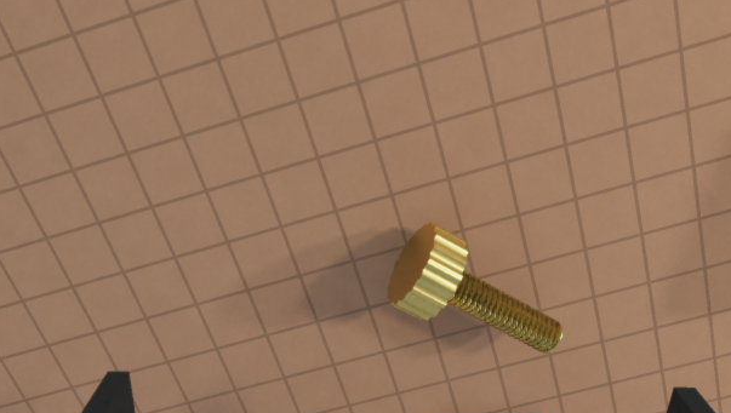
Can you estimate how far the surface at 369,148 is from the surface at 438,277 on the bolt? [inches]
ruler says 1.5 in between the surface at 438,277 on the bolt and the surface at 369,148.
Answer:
I get 1.5 in.
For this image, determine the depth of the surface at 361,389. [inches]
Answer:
6.8 in.
